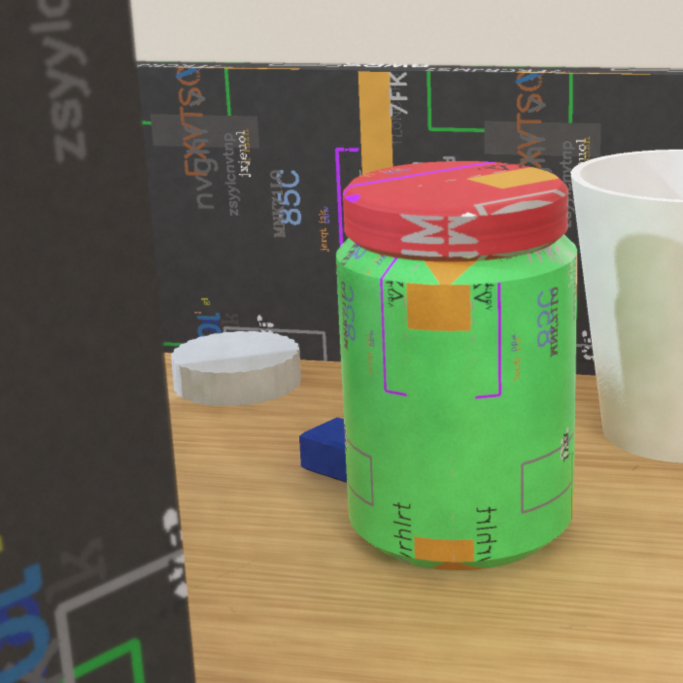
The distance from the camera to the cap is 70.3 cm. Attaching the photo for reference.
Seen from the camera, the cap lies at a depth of 70.3 cm.
